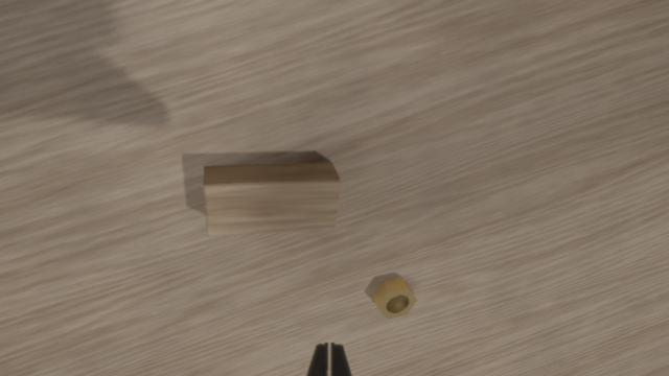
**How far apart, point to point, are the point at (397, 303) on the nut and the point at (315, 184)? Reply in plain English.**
Close to 4 in.

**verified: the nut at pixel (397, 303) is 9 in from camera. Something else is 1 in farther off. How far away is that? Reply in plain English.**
That comes to 10 in.

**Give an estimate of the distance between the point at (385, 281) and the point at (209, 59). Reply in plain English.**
I get 5 in.

